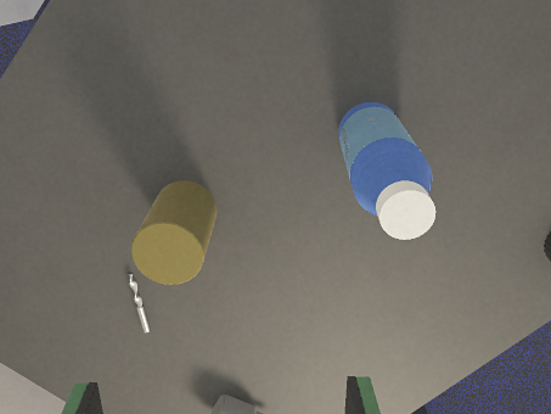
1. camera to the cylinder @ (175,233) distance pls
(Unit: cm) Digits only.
36.6
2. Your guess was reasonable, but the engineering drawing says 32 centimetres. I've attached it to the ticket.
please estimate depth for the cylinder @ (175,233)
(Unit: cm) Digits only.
32
